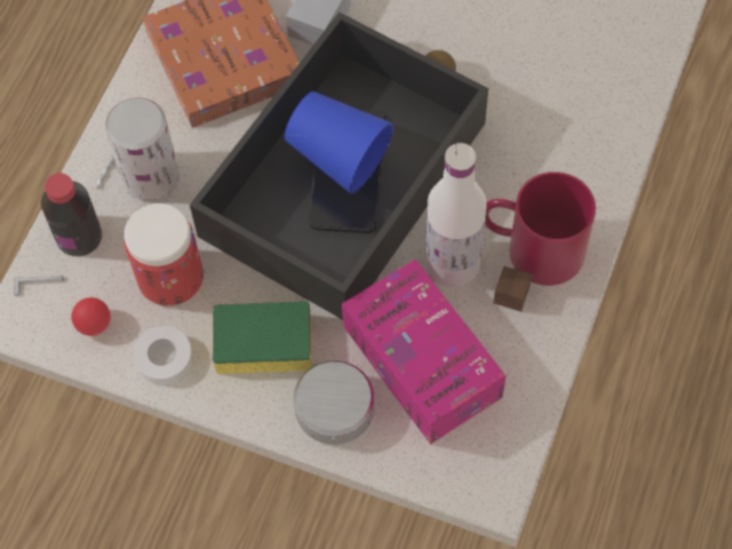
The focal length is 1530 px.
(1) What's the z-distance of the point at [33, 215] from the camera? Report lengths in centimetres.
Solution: Roughly 282 cm.
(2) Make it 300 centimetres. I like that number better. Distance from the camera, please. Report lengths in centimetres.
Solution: Roughly 282 cm.
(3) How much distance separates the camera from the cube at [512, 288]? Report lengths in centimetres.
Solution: Roughly 165 cm.
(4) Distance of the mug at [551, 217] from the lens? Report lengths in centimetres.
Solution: Roughly 172 cm.
